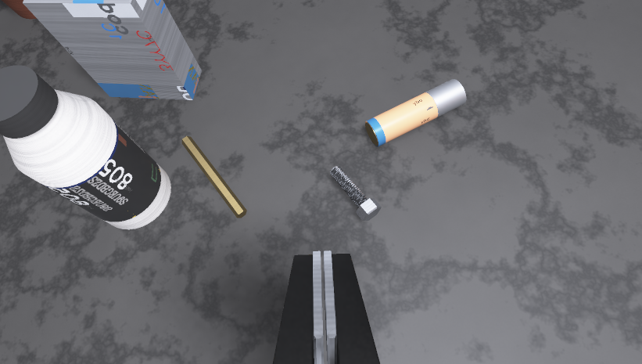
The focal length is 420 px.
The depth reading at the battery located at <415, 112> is 10.4 inches.
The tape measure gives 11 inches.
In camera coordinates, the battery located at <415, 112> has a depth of 11 inches.
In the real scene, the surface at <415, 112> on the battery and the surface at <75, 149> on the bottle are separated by 7.9 inches, point to point.
